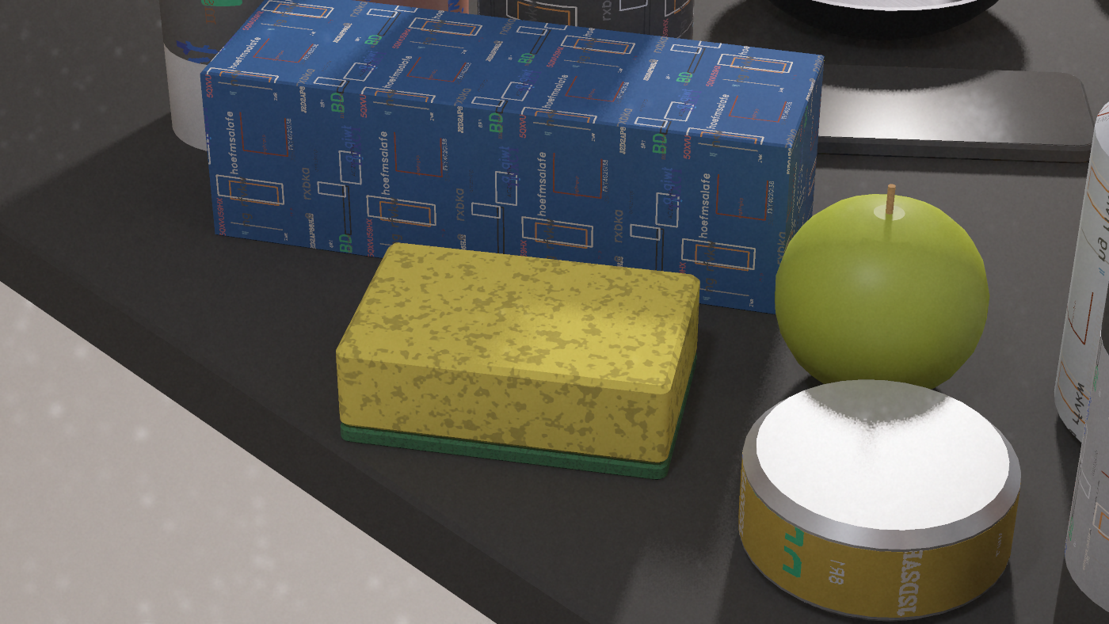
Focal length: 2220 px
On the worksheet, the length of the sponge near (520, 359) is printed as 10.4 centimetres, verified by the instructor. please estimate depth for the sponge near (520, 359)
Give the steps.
Actual span = 10.4 cm (given)
Edges: (343, 336), (691, 379)
Apparent span = √((691 − 343)² + (379 − 336)²) = 351 px
Depth = focal length × actual span ÷ apparent span = 2220 × 10.4 ÷ 351 = 65.8 cm
